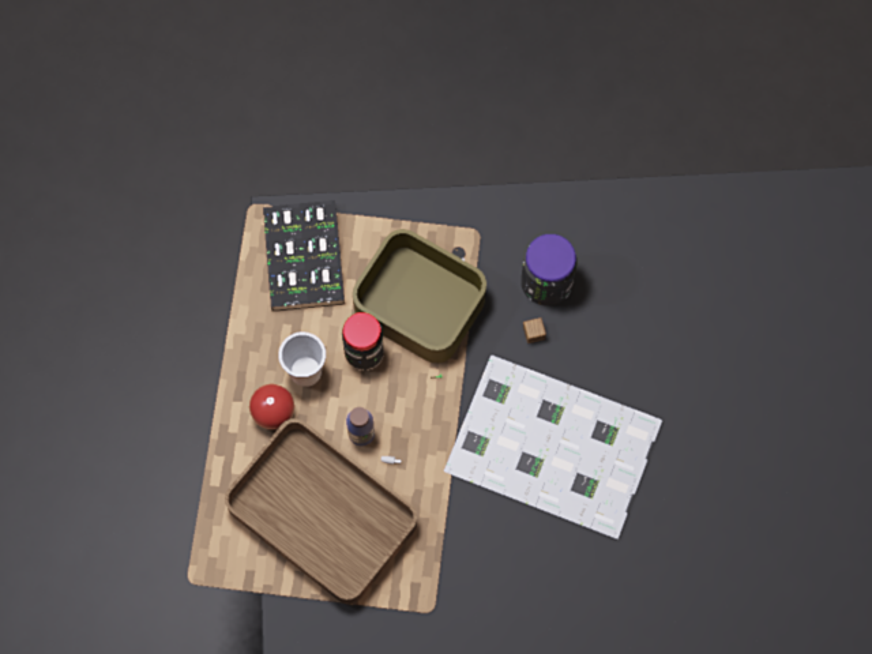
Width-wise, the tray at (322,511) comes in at 0.19 metres.
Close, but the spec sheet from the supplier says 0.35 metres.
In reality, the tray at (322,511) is 0.35 metres wide.
